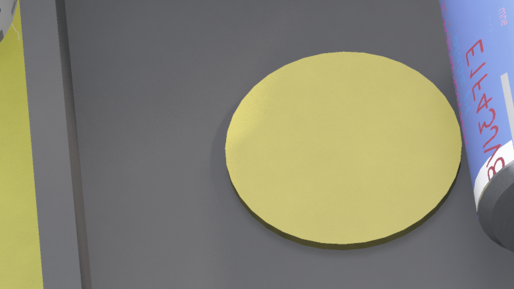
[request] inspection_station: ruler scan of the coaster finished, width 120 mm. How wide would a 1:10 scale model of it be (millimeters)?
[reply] Going by the figure you gave, it's 12 mm.
